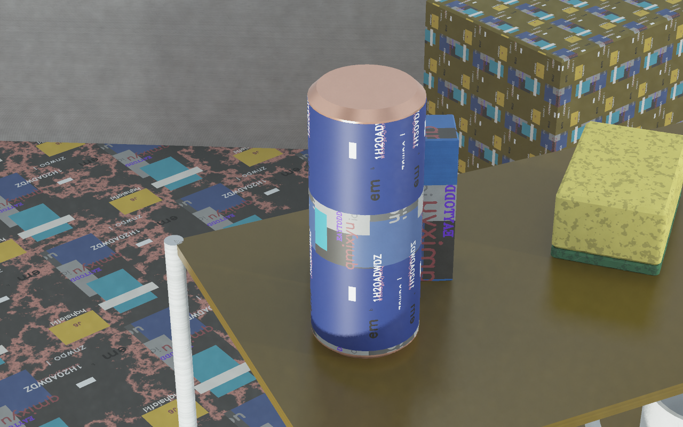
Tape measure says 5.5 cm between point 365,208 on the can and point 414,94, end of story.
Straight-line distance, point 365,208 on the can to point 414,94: 5.5 cm.
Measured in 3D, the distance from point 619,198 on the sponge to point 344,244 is 16.7 cm.
